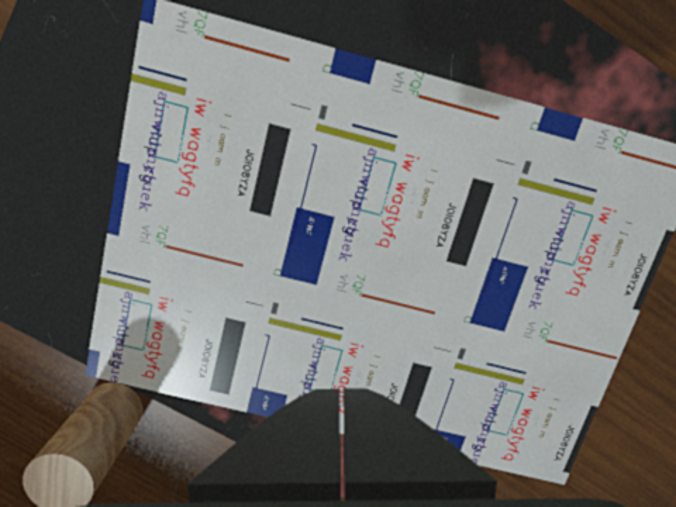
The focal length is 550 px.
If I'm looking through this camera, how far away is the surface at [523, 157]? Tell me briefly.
It's about 28.6 cm away.
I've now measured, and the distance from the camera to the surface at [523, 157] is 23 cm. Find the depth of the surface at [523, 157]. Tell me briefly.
23 cm from the camera.
